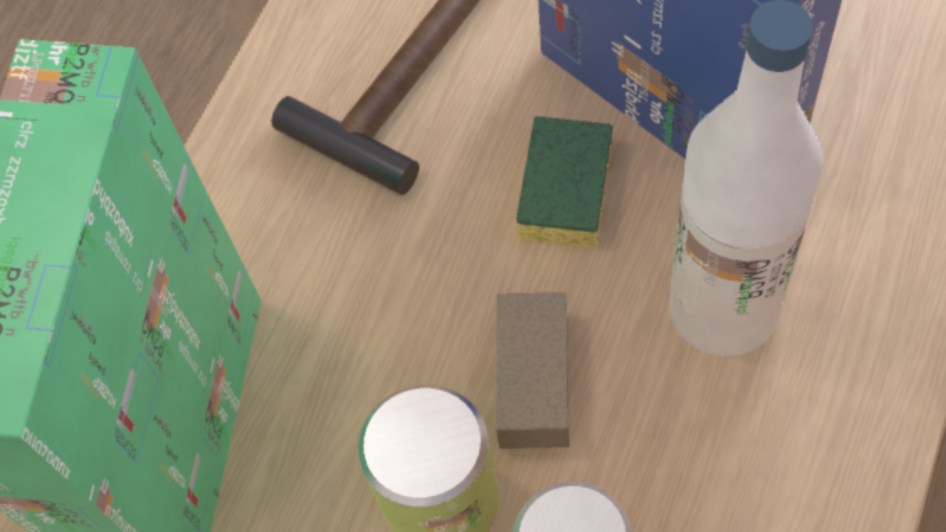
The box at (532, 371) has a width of 4.6cm.
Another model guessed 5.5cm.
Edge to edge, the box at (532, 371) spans 4.6cm.
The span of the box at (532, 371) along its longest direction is 10.2cm.
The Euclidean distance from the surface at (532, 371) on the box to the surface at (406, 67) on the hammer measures 26.5cm.
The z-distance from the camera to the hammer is 96.6cm.
